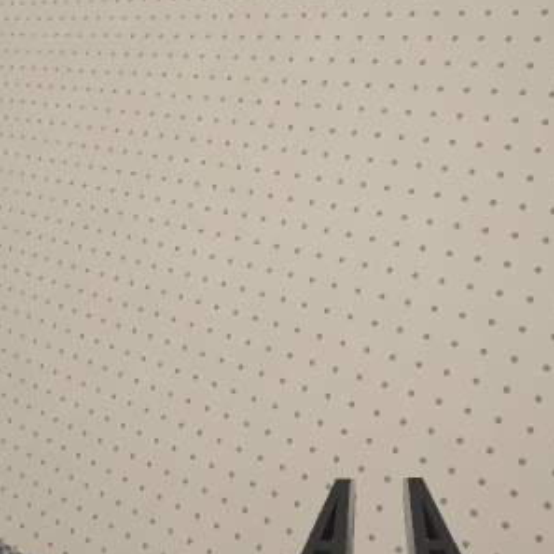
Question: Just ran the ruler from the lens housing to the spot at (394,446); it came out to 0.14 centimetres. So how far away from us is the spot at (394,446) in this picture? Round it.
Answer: I think there's been a mix-up: it looks like 18 centimetres, not 0.14 centimetres.

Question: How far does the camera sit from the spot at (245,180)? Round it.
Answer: 25 centimetres

